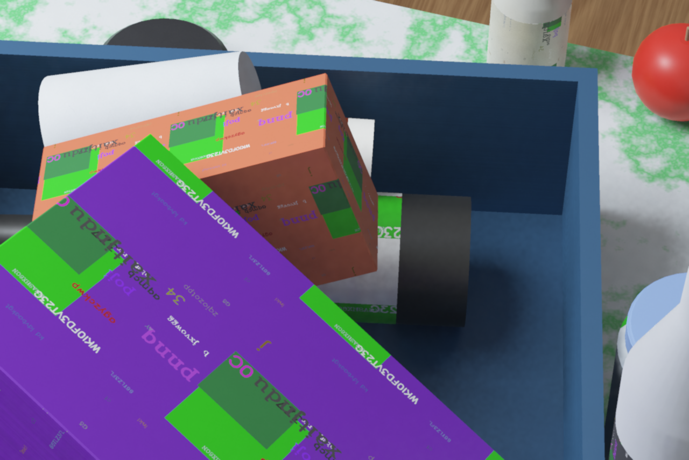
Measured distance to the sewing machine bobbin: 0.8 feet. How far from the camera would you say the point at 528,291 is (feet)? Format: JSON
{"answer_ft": 5.4}

